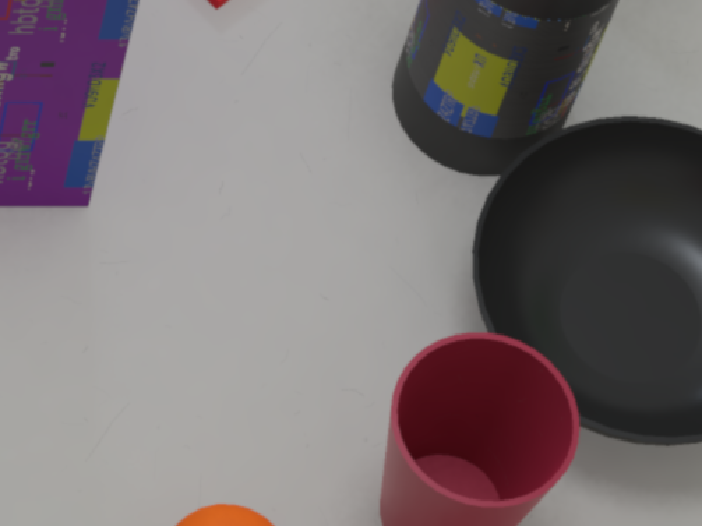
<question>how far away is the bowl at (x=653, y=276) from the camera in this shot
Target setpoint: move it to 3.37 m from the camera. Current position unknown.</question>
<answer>roughly 2.17 m</answer>
